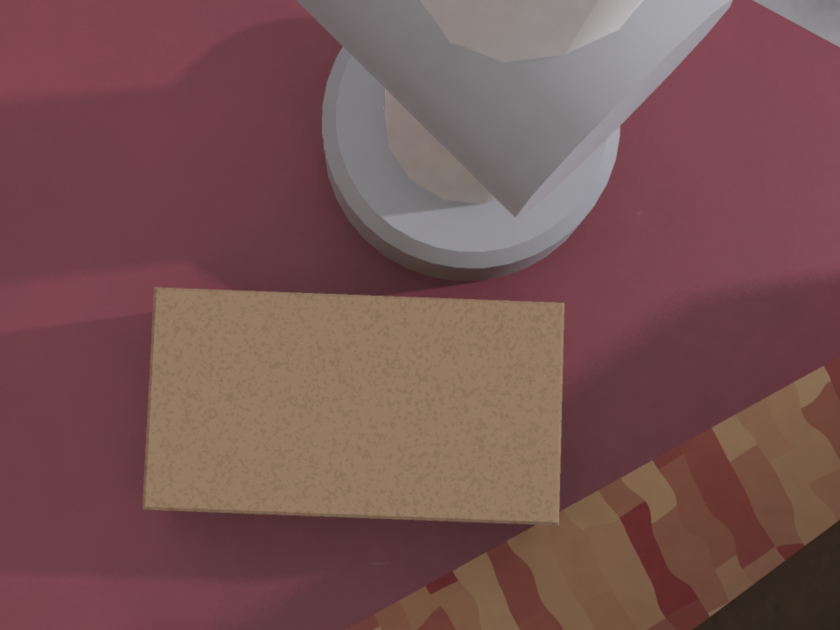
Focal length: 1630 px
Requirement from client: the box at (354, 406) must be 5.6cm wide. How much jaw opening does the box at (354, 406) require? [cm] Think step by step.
Distance ≈ 43.0 cm
Edges: (350, 516), (359, 295)
Apparent size = √((359 - 350)² + (516 - 295)²) = 221 px
Physical size = distance × apparent size / focal length = 43.0 × 221 / 1630 = 5.8 cm
